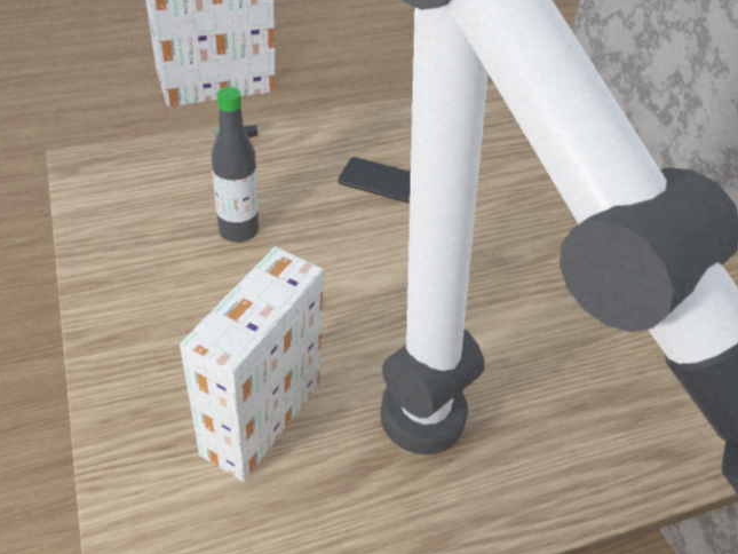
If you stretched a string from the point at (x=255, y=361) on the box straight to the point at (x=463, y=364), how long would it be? 22.5 cm.
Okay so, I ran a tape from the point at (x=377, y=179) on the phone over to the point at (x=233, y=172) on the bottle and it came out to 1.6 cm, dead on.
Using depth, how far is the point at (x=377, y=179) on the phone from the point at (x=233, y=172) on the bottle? That 1.6 cm doesn't fit this picture. I'd estimate 28.1 cm.
